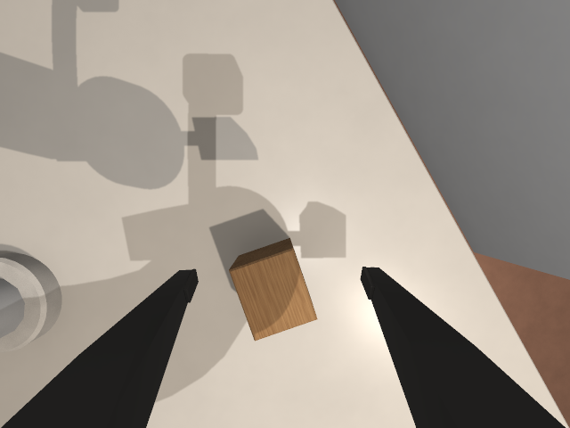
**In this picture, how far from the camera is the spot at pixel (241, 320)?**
265 mm or so.

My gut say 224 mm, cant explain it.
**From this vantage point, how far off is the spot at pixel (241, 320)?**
The camera is 265 mm from the spot at pixel (241, 320).

